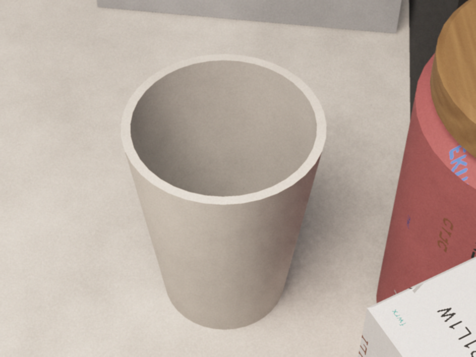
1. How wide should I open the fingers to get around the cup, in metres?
Around 0.061 m, I'd say.
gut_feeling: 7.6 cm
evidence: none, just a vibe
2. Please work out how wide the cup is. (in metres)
The cup: about 0.061 m.
